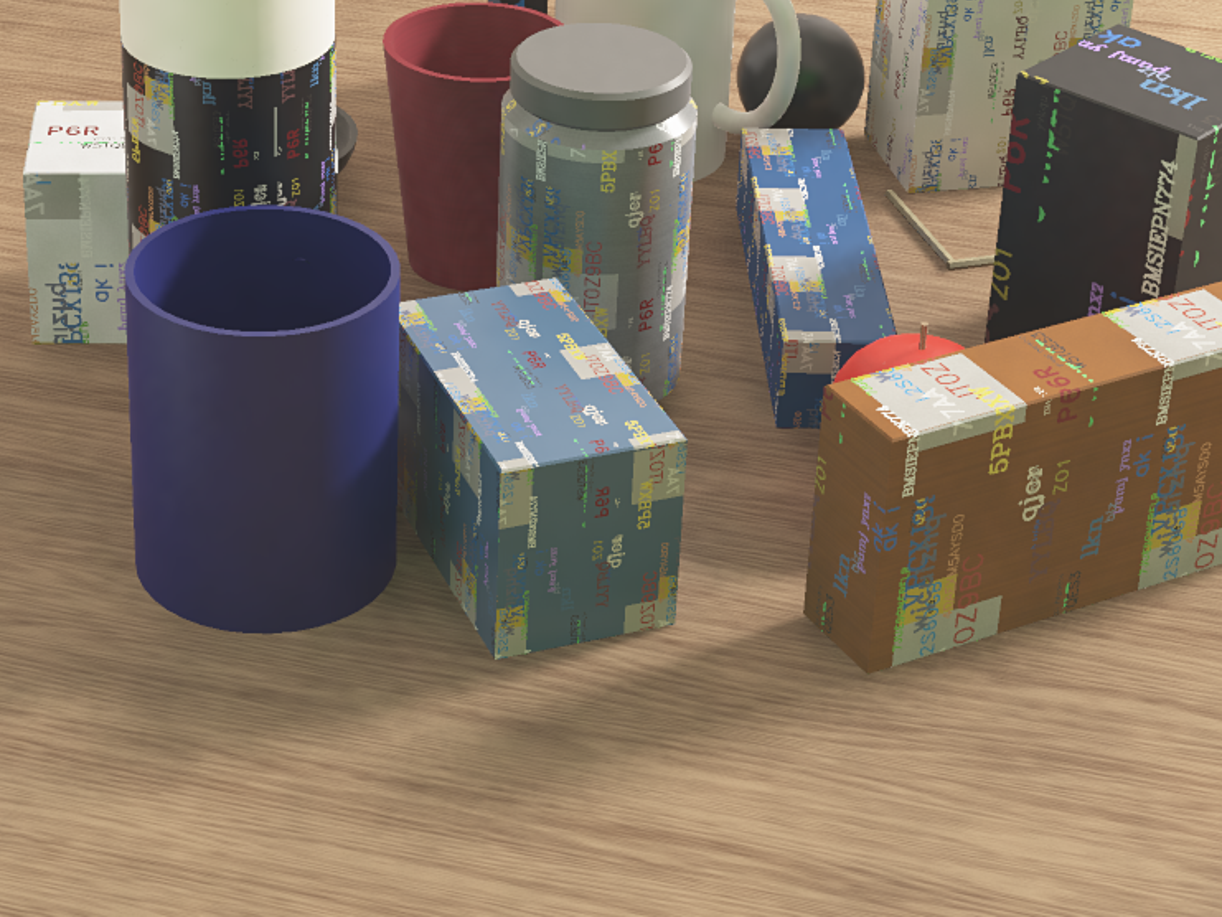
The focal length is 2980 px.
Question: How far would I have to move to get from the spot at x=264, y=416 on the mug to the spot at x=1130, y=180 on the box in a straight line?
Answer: 0.347 m

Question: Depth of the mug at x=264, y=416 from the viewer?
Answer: 0.956 m

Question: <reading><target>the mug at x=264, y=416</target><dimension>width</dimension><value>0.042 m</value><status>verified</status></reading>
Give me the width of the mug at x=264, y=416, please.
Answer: 0.042 m

